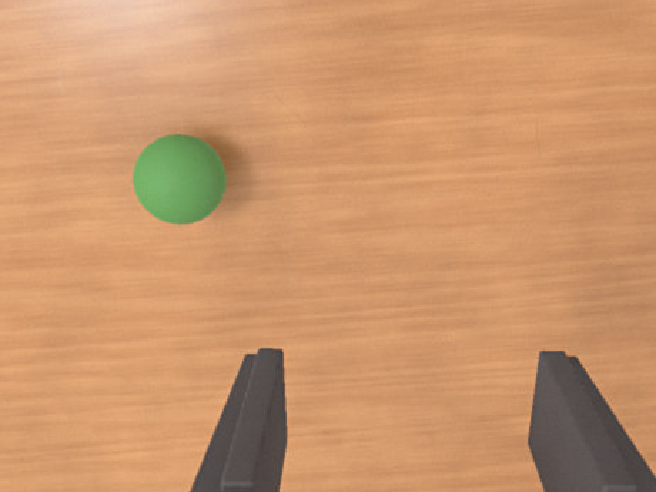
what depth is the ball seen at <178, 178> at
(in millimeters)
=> 286 mm
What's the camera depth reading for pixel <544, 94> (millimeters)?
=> 304 mm
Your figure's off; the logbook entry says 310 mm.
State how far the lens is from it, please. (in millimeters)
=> 310 mm
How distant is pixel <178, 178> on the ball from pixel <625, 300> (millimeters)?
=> 246 mm
